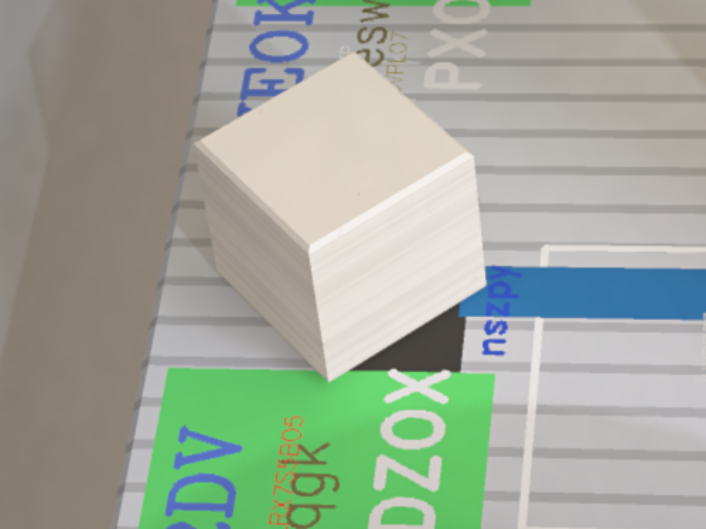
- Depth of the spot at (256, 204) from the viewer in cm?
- 67.1 cm
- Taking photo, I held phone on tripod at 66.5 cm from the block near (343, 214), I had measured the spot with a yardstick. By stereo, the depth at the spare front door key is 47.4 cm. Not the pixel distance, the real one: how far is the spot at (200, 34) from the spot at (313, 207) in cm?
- 34.1 cm
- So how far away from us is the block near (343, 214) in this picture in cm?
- 66.5 cm
